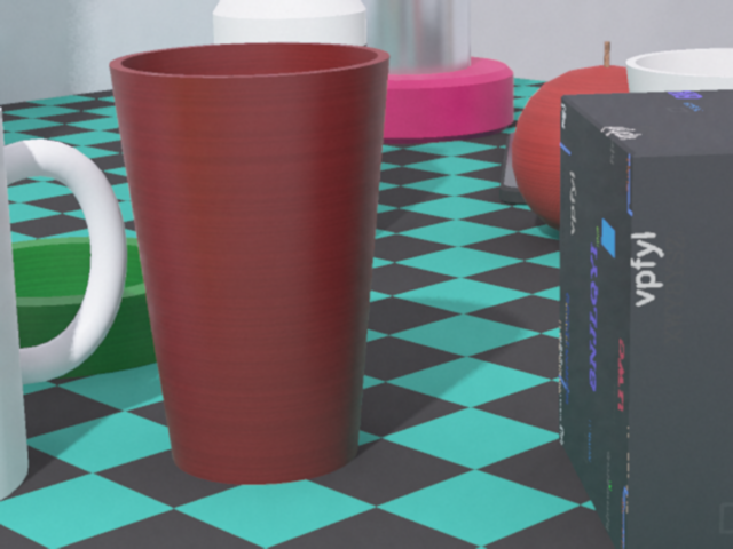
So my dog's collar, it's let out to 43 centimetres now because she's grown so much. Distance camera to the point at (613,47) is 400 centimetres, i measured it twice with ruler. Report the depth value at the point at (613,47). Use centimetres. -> 400
